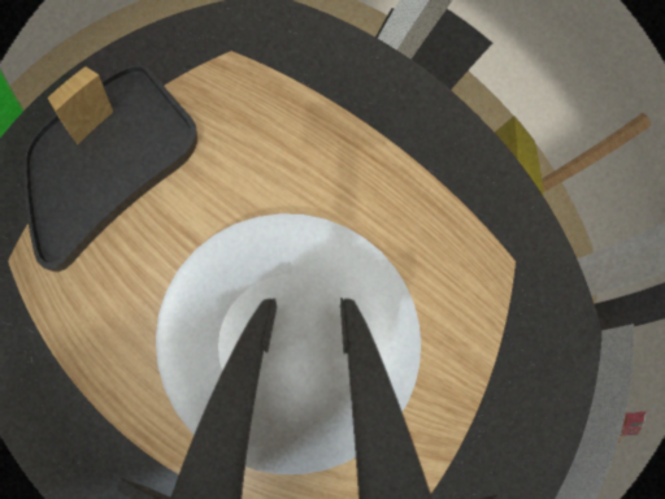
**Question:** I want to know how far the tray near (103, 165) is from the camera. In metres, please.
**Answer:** 0.13 metres.

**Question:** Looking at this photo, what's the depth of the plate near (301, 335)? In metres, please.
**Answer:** Somewhere near 0.15 metres.

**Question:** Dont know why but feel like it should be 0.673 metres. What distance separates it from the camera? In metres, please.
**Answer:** I'd say 0.15 metres.

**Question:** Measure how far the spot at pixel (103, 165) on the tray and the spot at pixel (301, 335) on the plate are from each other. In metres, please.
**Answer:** Estimated: 0.227 metres.

